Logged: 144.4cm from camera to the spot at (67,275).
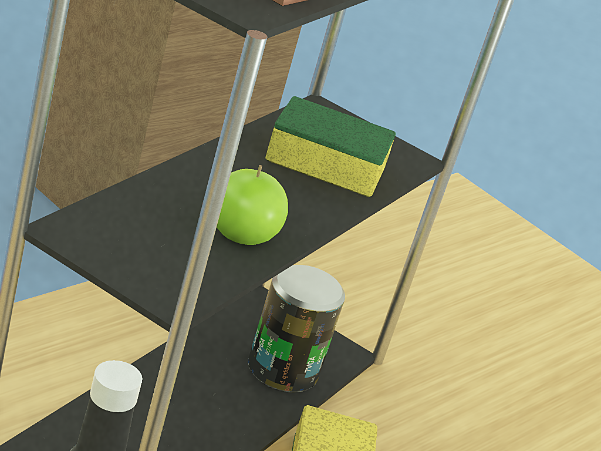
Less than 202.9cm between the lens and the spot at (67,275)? yes
